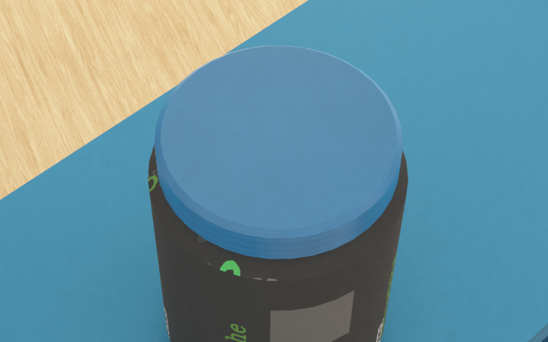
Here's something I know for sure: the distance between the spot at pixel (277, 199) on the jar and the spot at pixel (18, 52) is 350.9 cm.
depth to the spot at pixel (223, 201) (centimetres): 48.5
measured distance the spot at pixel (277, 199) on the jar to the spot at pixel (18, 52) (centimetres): 350.9
